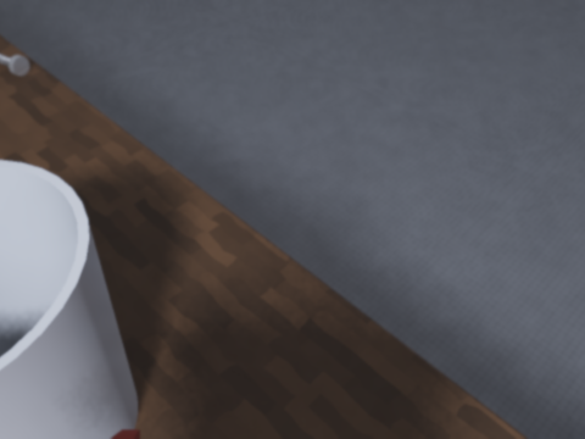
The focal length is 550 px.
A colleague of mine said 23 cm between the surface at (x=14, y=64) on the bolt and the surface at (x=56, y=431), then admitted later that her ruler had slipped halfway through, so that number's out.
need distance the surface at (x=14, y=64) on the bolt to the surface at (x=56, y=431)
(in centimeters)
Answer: 32.2 cm
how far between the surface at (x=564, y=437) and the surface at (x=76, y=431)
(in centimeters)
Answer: 106.3 cm
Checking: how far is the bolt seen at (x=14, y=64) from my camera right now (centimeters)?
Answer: 40.2 cm
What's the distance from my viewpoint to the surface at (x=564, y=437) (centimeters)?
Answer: 100.9 cm
